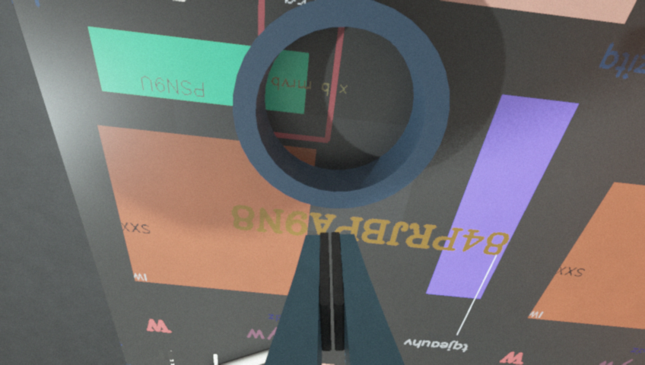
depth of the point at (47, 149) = 996 millimeters.
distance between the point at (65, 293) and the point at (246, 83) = 1616 millimeters.
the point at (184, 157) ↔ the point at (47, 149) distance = 1116 millimeters.
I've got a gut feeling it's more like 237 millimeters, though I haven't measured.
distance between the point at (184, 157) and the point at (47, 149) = 1116 millimeters.
